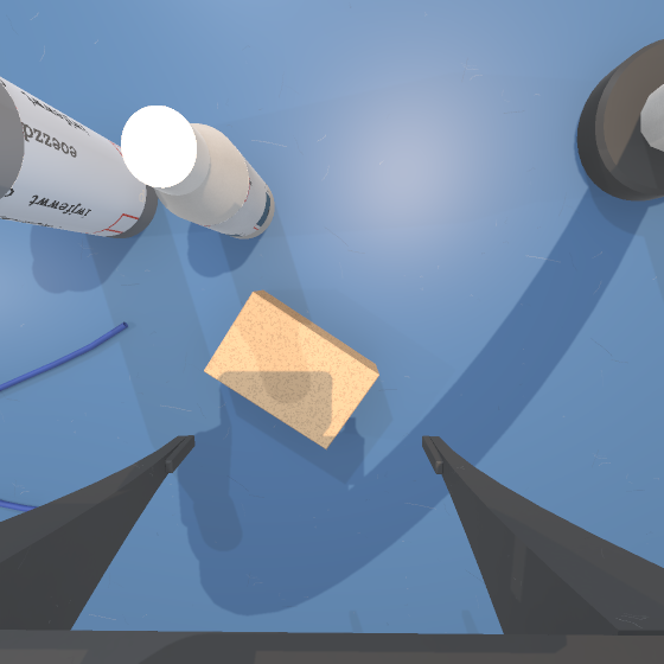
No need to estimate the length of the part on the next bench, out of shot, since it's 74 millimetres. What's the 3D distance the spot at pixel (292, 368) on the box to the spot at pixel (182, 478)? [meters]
0.142 meters.
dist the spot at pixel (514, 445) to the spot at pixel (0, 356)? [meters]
0.402 meters.
